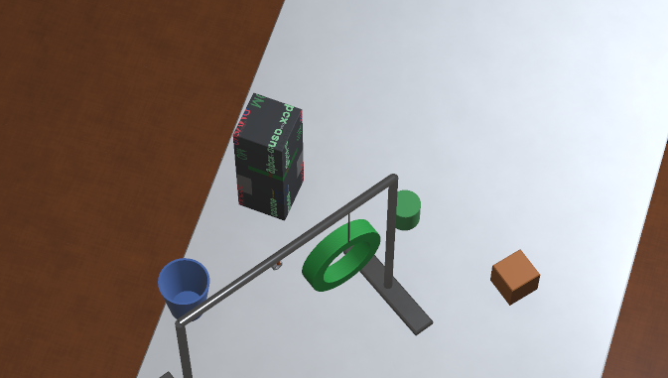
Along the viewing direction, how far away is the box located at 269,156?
In camera coordinates, the box located at 269,156 has a depth of 2.78m.

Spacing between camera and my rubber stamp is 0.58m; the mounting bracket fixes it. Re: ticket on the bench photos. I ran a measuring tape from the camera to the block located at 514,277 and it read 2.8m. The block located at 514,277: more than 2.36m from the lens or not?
Yep

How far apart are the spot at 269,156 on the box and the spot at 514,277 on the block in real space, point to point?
In the real scene, the spot at 269,156 on the box and the spot at 514,277 on the block are separated by 0.37m, point to point.

